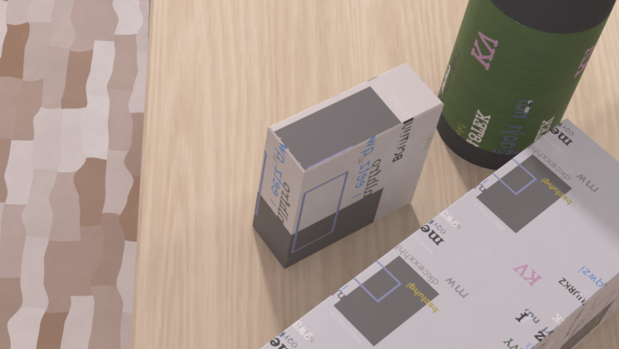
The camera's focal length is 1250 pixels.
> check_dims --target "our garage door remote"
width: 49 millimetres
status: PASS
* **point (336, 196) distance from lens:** 602 millimetres
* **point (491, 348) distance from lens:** 533 millimetres
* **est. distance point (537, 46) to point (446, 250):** 115 millimetres
